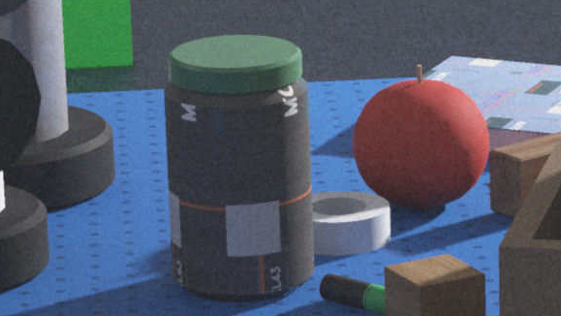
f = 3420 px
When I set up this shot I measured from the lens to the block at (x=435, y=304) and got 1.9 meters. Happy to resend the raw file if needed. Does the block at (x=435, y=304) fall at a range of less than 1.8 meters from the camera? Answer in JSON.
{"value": false}

